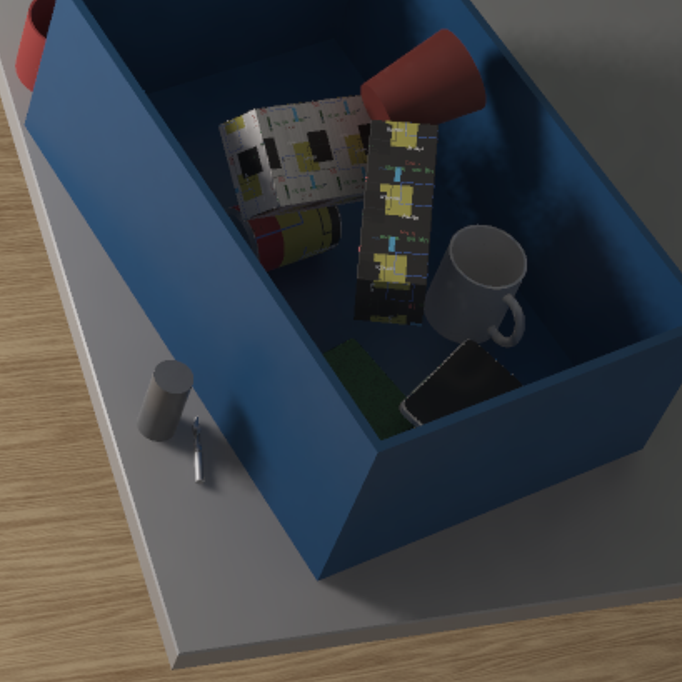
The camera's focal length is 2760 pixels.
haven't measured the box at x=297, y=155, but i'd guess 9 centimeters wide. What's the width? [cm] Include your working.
Depth ≈ 273.7 cm
Edge pixels: (291, 104), (309, 208)
Size in the image = √((309 - 291)² + (208 - 104)²) = 106 px
Physical size = depth · size in the image / focal length = 273.7 · 106 / 2760 = 10.5 cm
